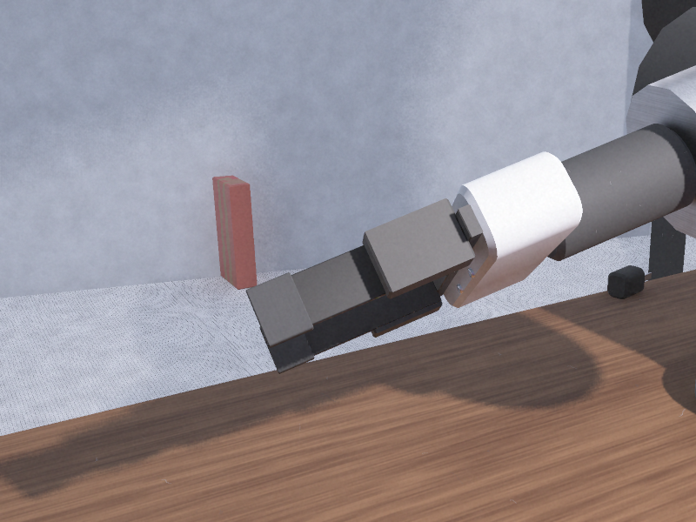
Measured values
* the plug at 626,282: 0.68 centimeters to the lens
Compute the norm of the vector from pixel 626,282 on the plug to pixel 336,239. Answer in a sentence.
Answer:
My estimate is 214 centimeters.
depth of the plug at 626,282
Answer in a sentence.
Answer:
Roughly 86 centimeters. The 0.68 centimeters figure must have the wrong number or unit.
